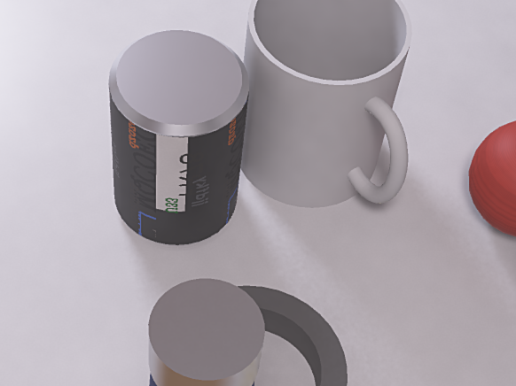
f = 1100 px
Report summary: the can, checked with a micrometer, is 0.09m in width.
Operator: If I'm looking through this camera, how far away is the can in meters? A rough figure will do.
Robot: 0.72
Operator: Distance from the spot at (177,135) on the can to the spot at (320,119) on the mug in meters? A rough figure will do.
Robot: 0.11
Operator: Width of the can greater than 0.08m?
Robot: Yes
